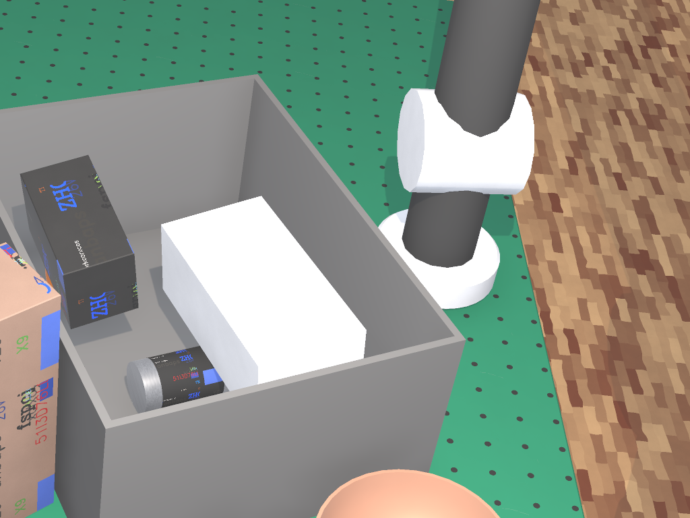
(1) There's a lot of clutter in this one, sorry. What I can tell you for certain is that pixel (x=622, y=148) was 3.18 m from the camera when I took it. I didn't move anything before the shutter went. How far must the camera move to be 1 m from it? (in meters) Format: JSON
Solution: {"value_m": 2.18}
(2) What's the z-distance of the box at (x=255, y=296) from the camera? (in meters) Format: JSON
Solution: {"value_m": 1.173}
